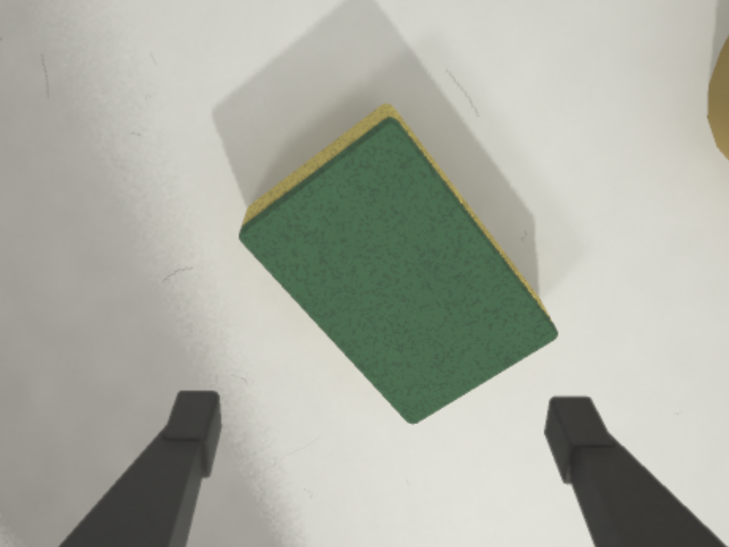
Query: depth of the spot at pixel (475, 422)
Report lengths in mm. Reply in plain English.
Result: 296 millimetres from the camera.
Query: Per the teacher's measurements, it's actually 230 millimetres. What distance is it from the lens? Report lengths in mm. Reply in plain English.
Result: The answer is 230 millimetres.
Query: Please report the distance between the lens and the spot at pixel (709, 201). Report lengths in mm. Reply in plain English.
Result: It's 197 millimetres away.
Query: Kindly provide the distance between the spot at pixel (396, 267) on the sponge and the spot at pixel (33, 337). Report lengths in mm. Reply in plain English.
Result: It comes to 116 millimetres.
